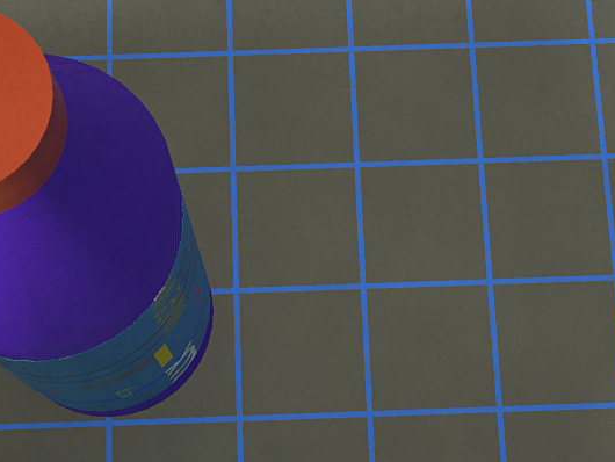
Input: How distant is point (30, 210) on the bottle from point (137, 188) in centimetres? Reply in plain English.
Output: roughly 2.6 cm
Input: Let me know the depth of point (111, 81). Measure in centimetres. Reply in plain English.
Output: The depth is 24.1 cm.
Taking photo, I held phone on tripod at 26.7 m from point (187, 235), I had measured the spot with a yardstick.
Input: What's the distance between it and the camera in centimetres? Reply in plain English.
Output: 26.7 m can't be right. It looks like about 26.7 cm.
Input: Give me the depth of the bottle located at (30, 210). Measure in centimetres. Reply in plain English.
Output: Approximately 20.6 cm.
